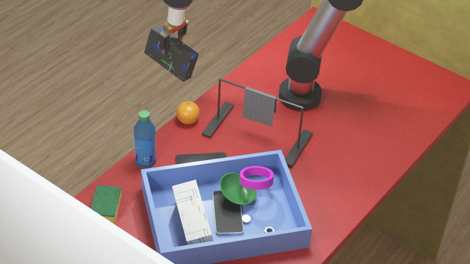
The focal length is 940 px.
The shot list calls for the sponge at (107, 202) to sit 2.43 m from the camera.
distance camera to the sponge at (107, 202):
2.53 m
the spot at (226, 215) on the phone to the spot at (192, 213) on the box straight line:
0.12 m
